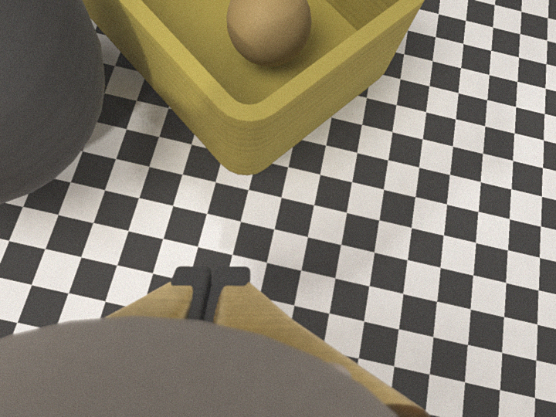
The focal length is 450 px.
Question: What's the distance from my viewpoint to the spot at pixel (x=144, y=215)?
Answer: 0.13 m

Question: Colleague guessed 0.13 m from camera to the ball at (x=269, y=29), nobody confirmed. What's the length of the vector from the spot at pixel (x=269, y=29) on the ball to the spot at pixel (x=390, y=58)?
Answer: 0.041 m

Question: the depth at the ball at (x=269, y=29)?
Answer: 0.124 m

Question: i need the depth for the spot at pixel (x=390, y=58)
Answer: 0.14 m

